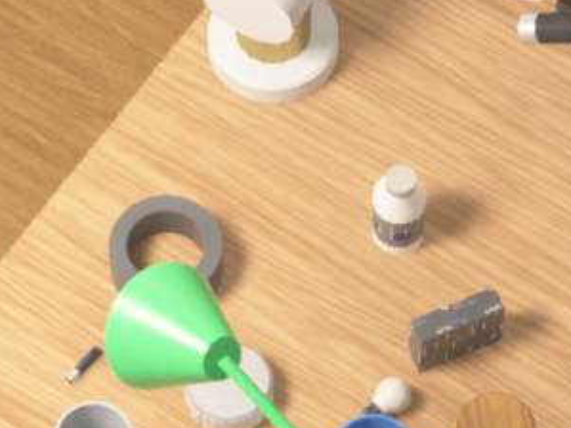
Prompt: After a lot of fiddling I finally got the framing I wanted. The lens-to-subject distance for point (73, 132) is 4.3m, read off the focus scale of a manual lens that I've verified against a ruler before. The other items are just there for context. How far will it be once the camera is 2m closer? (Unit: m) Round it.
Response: 2.3m

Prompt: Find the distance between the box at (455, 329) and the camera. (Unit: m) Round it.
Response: 3.3m

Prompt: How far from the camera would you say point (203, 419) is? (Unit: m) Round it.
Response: 3.3m

